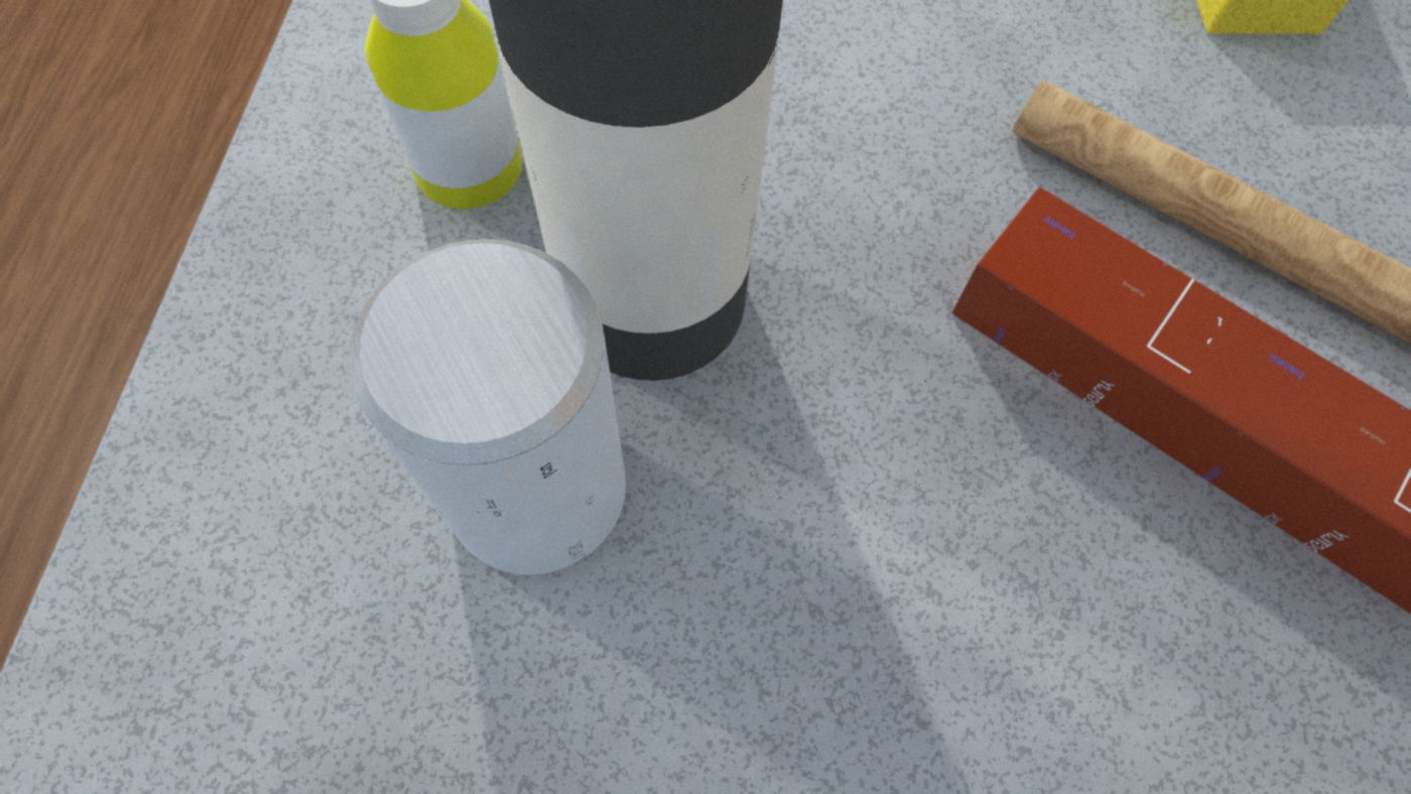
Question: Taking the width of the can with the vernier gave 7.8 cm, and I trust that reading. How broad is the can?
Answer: 7.8 cm.

